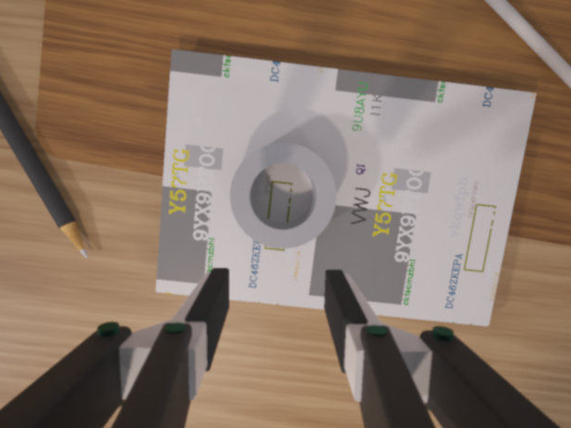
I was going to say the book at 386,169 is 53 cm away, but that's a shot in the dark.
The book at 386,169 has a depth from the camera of 20 cm.
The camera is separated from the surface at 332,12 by 19 cm.
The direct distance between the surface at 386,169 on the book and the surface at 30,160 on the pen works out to 19 cm.
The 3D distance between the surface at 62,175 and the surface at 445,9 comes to 22 cm.
